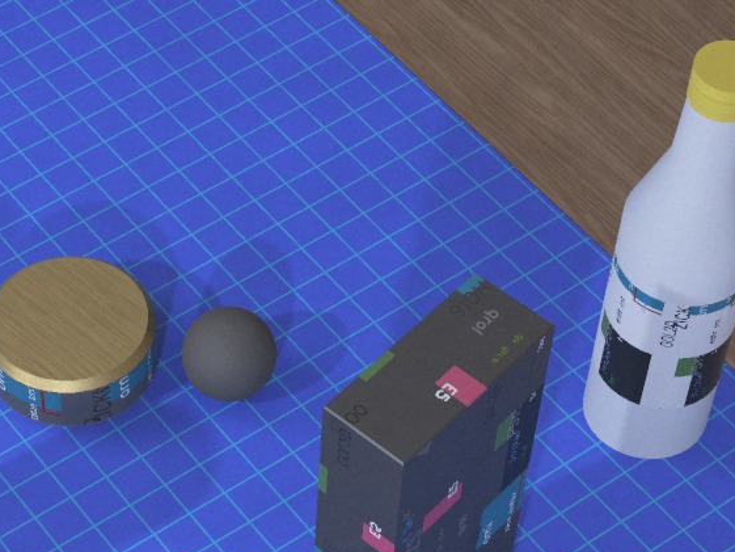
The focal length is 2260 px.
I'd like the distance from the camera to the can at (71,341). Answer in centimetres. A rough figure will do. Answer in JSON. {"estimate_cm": 109}
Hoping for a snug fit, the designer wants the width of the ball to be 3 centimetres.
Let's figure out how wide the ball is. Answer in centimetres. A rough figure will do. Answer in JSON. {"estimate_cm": 4}
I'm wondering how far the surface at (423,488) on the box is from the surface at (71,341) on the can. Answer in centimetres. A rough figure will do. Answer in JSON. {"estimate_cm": 26}
